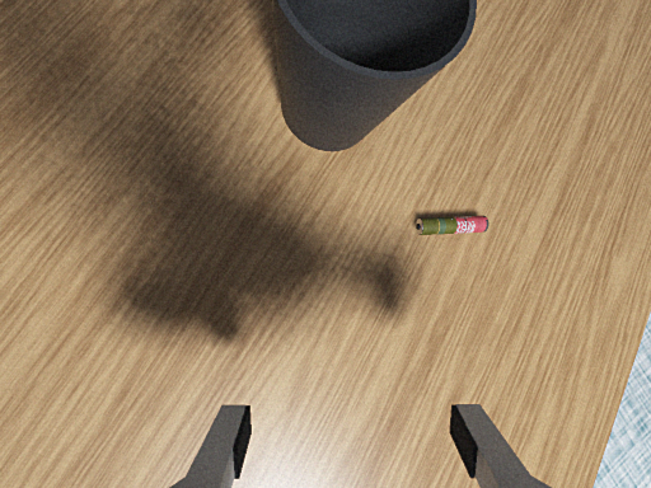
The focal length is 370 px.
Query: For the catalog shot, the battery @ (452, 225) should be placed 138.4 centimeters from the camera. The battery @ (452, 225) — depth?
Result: Somewhere near 22.4 centimeters.
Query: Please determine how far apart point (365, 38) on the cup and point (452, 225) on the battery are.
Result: I'd say 11.8 centimeters.
